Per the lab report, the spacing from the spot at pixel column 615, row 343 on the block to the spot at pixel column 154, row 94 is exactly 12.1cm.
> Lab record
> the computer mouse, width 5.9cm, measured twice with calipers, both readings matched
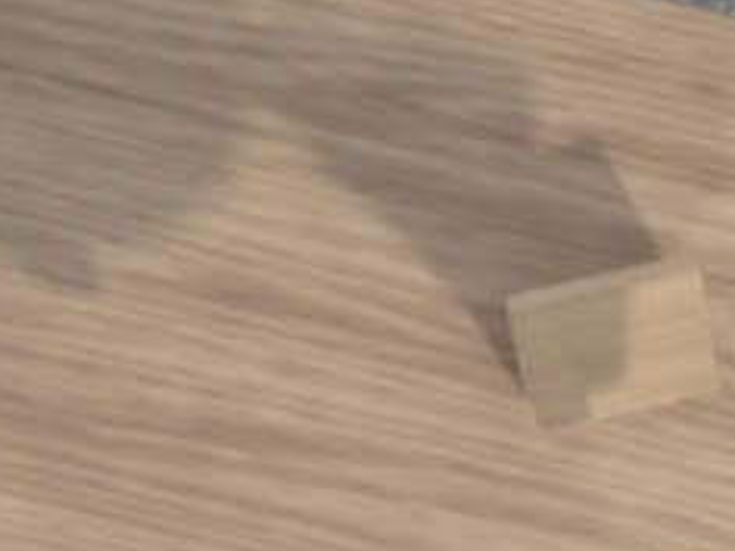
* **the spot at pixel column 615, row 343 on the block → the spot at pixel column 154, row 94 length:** 12.1cm
